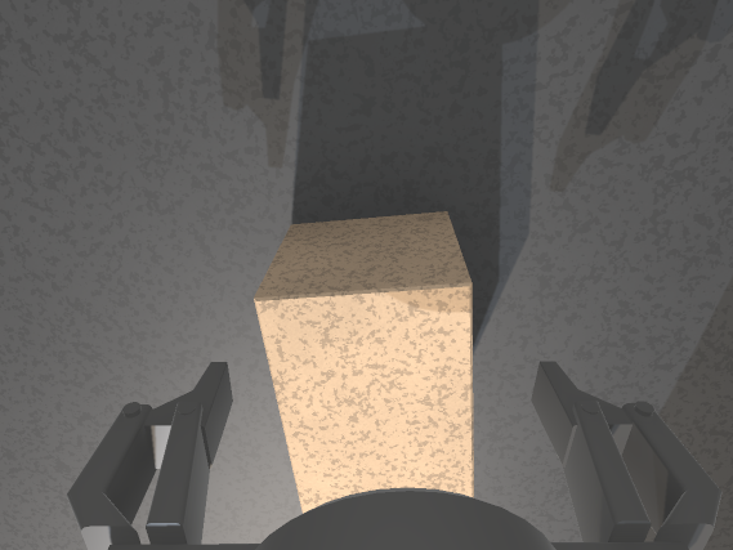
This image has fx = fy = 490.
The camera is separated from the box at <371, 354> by 5.9 in.
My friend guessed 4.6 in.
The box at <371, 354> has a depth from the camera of 5.9 in.
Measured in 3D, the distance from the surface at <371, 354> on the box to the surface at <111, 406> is 6.6 in.
